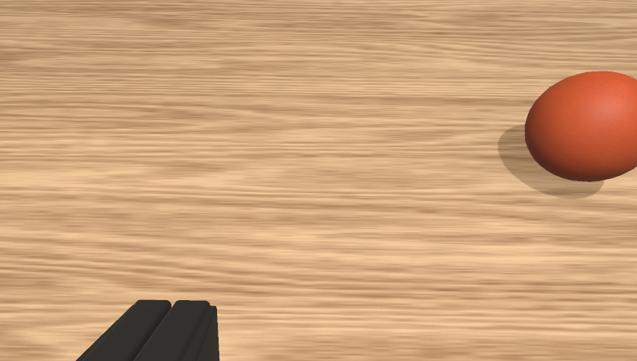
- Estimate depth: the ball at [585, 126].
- 0.12 meters
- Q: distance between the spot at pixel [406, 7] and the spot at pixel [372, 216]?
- 0.176 meters
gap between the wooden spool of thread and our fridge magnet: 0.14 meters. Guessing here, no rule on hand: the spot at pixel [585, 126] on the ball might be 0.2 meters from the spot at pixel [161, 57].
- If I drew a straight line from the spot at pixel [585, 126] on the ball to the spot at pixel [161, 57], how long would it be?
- 0.209 meters
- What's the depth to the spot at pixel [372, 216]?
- 0.136 meters
